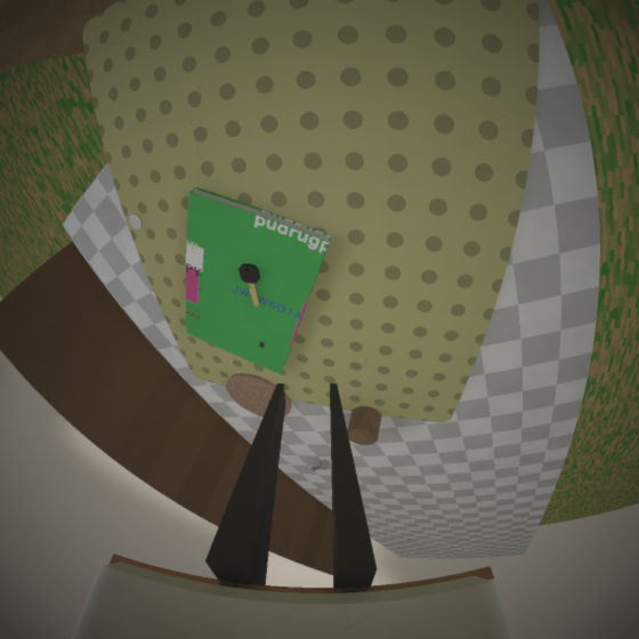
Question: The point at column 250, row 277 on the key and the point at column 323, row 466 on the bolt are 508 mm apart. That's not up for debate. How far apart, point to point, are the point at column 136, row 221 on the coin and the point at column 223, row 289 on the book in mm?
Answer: 162 mm

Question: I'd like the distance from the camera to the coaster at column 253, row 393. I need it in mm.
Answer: 566 mm

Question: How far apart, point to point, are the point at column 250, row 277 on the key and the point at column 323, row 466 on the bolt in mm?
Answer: 508 mm

